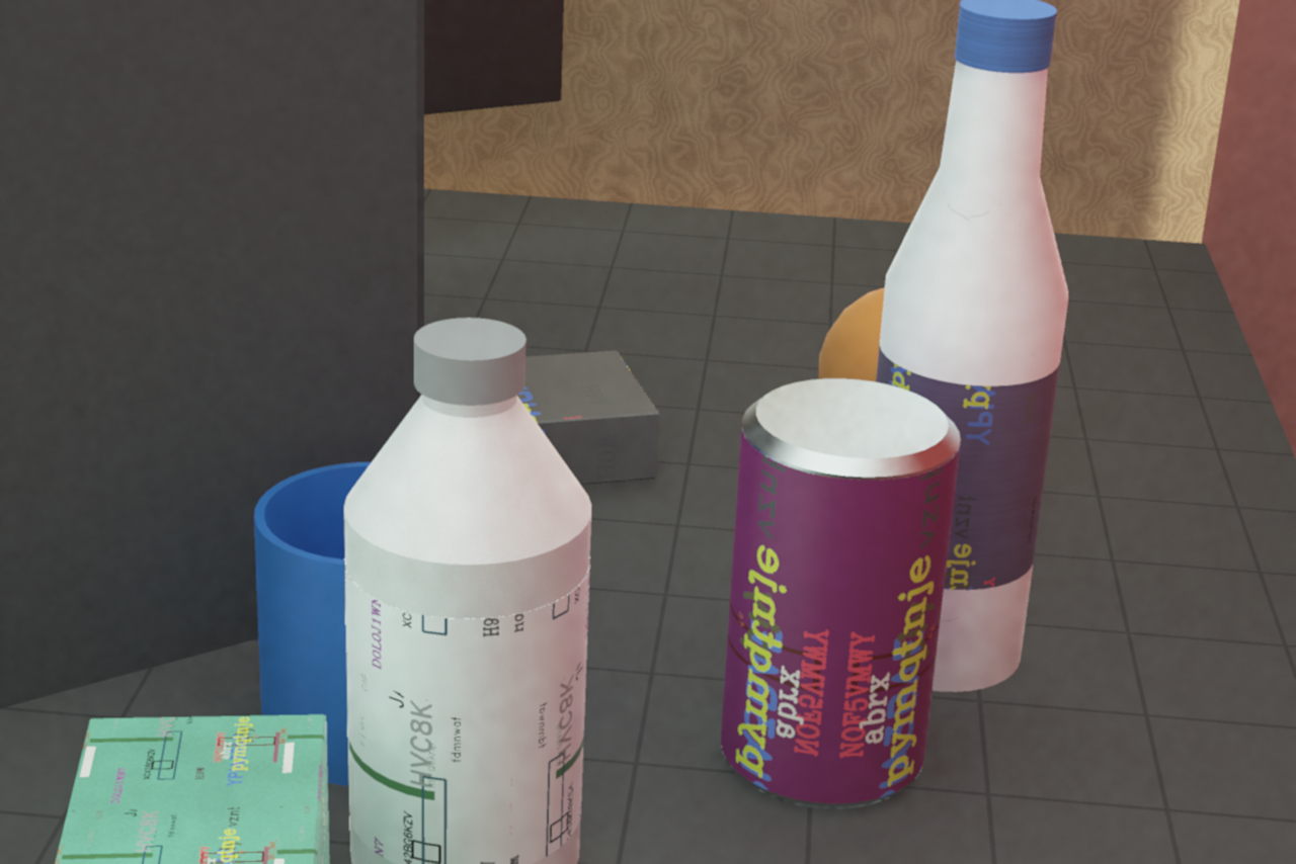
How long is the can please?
approx. 13.3 centimeters
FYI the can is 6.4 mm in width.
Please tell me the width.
I think there's been a mix-up: it looks like 6.4 centimeters, not 6.4 mm.
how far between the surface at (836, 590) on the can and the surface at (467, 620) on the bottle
approx. 12.1 centimeters
